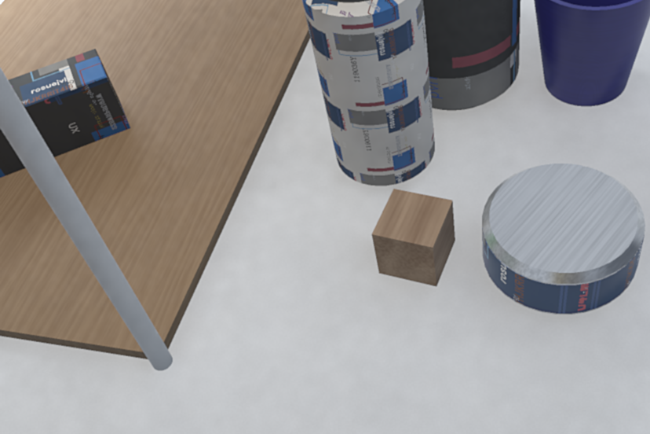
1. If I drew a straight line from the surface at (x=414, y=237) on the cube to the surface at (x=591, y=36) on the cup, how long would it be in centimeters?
~16.6 centimetres
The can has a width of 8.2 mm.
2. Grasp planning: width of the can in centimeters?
That 8.2 mm doesn't fit this picture. I'd estimate 8.2 centimetres.
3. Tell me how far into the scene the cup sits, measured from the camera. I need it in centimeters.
~47.7 centimetres
